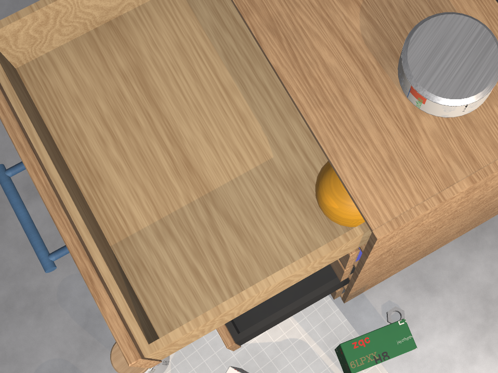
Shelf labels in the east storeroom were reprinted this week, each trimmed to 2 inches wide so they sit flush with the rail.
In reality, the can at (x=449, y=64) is 3 inches wide.
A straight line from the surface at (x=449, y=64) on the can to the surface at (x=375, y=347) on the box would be 17 inches long.
